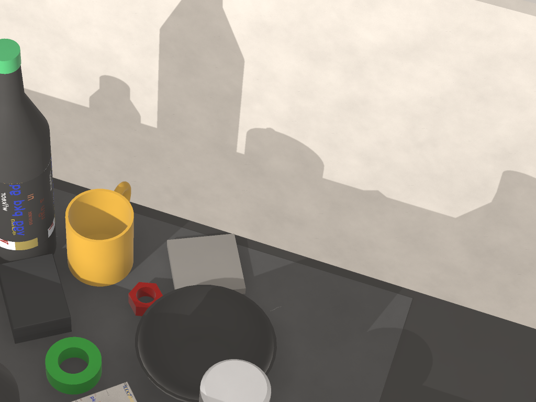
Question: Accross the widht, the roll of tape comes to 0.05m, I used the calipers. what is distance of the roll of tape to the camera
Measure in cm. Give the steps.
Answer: Actual span ~ 5.0 cm (given)
Edges: (45, 365), (101, 365)
Span in the image = 101 - 45 = 56 px
Focal length ~ 1440 px
Distance from the camera = focal length * actual span / span in the image = 1440 * 5.0 / 56 = 128.6 cm
